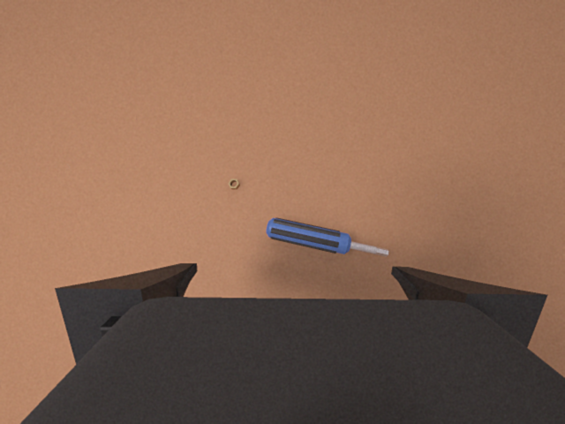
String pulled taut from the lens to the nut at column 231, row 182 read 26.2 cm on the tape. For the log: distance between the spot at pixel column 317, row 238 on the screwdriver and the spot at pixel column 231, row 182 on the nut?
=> ~11.9 cm
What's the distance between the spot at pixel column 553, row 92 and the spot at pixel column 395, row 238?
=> ~25.1 cm
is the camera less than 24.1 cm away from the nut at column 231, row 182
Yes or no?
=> no
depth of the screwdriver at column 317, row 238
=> ~21.8 cm
